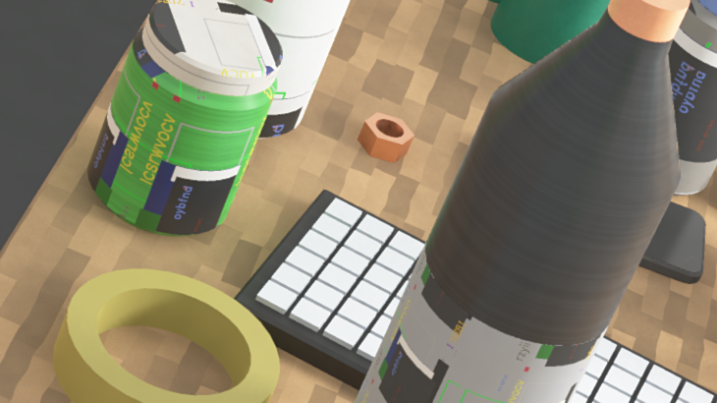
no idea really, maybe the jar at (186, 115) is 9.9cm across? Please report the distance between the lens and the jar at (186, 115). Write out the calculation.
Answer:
Physical size ≈ 7.5 cm
Edges: (116, 88), (255, 143)
Apparent size = sqrt((255 - 116)^2 + (143 - 88)^2) = 149 px
Focal length ≈ 2730 px
Distance from the camera = focal length * physical size / apparent size = 2730 * 7.5 / 149 = 137.4 cm
